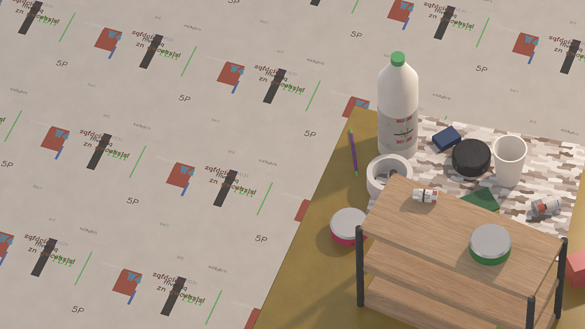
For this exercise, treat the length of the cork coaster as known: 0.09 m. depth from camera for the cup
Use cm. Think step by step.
True size ~ 11.5 cm
Endpoints: (509, 135), (509, 187)
Apparent size = 187 - 135 = 52 px
Focal length ~ 2580 px
Distance from the camera = focal length * true size / apparent size = 2580 * 11.5 / 52 = 570.6 cm
